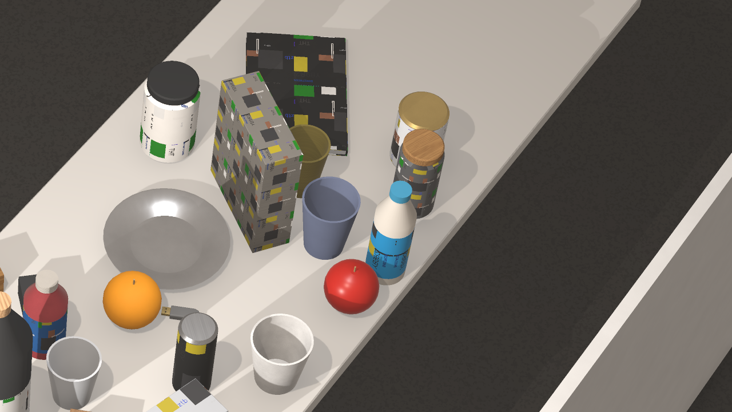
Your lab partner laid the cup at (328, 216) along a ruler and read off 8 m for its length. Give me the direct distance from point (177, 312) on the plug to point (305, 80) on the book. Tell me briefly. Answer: Looks like 0.47 m.
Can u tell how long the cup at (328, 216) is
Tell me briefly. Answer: About 0.12 m, going by the photo. Is 8 m a typo?
